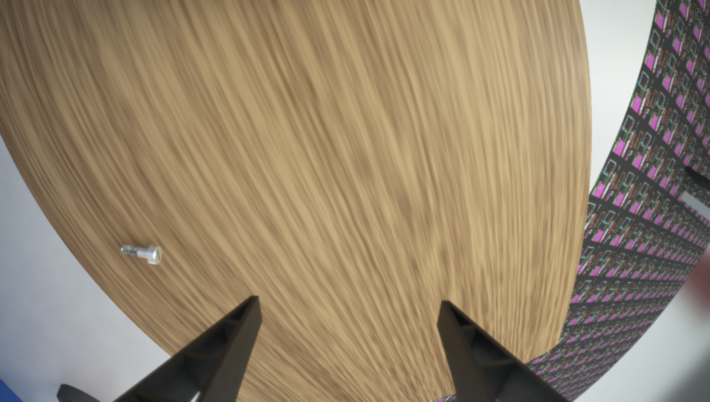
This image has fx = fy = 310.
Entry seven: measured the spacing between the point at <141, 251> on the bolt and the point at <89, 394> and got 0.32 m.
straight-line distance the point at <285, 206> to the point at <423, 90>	0.07 m
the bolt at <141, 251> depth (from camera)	0.12 m
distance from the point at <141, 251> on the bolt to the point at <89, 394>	0.32 m
